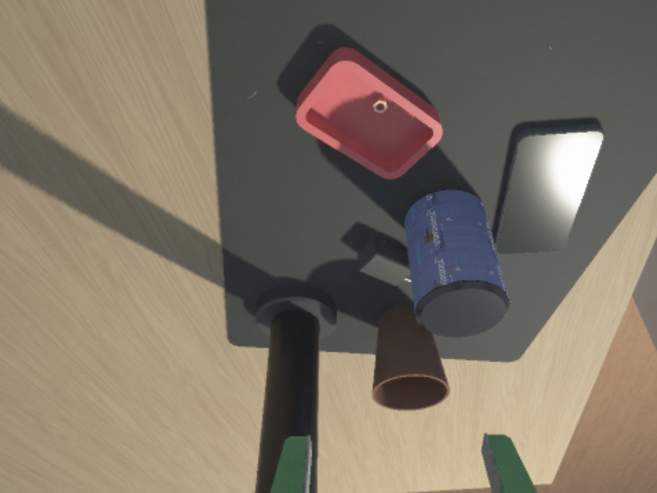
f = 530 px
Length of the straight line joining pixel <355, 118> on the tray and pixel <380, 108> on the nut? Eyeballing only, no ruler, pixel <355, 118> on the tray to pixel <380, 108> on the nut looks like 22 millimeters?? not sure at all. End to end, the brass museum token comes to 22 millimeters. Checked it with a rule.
about 21 millimeters
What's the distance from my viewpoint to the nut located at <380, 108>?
about 401 millimeters
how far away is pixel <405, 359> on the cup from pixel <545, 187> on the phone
about 215 millimeters
